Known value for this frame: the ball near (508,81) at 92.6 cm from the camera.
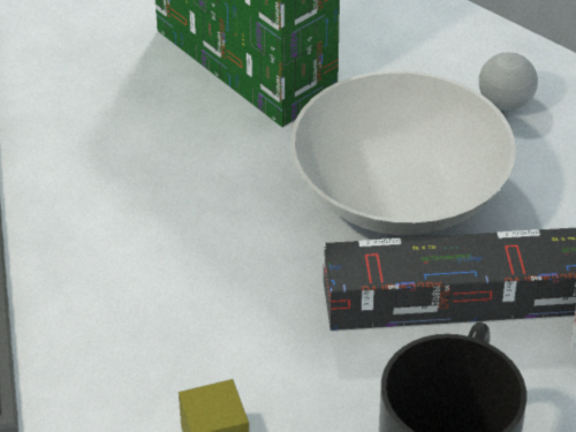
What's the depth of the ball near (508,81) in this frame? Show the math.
Distance = 92.6 cm, as given
There's nothing to calculate: the depth is 92.6 cm.
